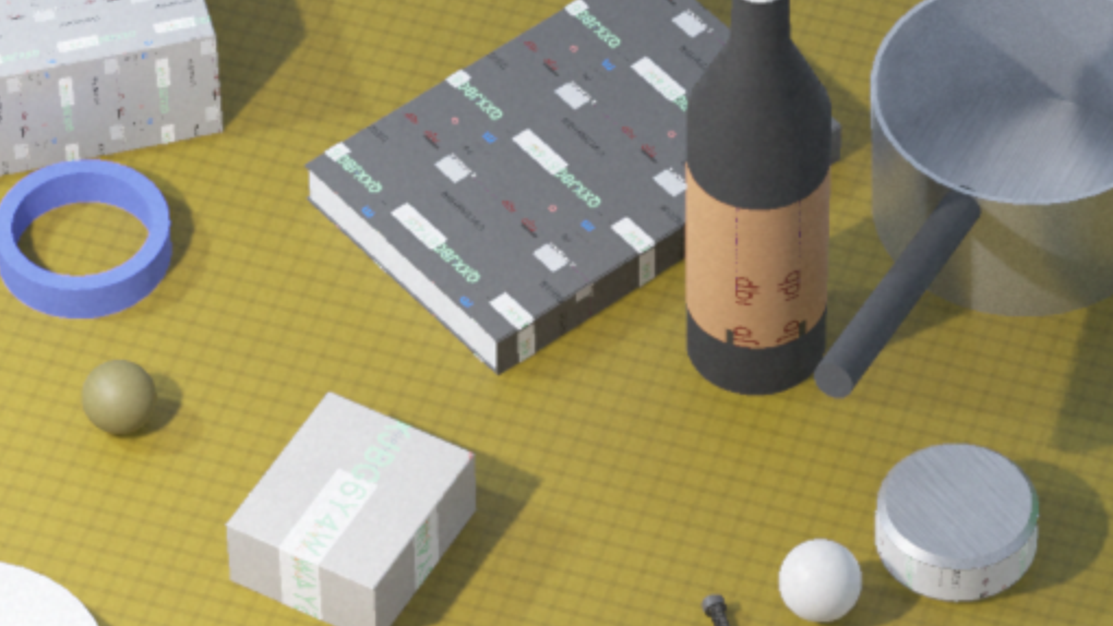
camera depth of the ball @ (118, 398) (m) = 3.45
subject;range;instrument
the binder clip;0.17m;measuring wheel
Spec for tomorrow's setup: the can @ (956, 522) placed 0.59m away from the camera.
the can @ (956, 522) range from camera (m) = 3.42
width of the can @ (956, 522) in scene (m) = 0.08
